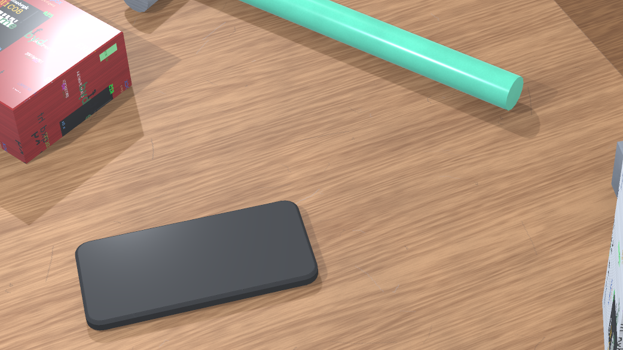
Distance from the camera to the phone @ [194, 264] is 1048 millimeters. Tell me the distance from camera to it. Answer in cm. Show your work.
Depth = 104.8 cm (given)
No estimate is needed, so the answer is 104.8 cm.
